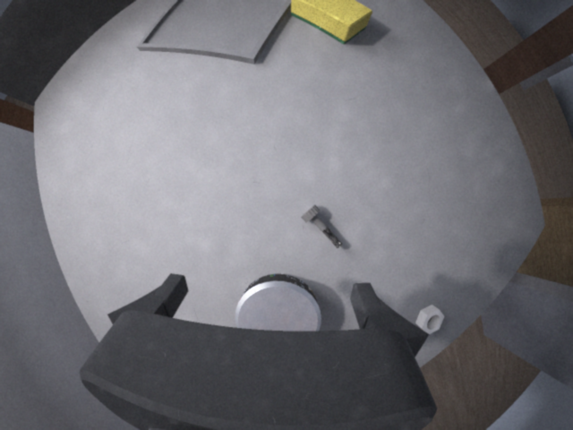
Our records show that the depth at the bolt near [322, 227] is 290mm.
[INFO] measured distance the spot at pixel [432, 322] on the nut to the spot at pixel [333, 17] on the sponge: 543mm
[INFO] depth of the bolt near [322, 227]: 290mm
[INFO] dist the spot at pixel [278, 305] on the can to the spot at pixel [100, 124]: 465mm
